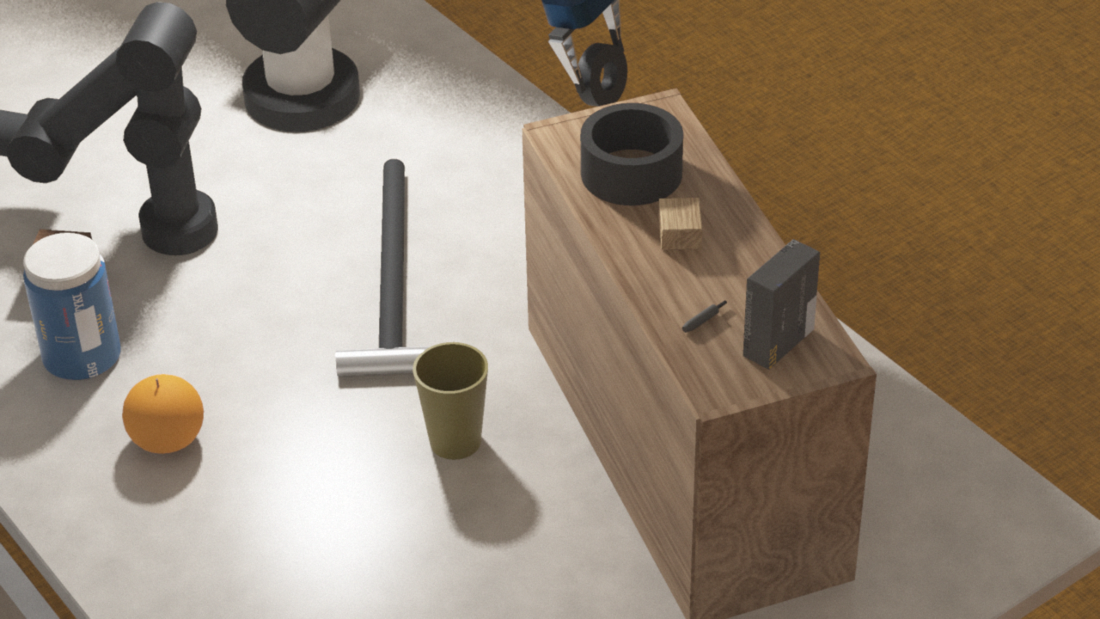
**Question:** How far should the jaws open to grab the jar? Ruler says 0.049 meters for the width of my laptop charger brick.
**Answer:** ~0.08 meters

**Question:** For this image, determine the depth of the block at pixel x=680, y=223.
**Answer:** ~2.07 meters

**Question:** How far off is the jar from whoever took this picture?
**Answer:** ~2.28 meters

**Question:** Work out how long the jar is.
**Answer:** ~0.15 meters

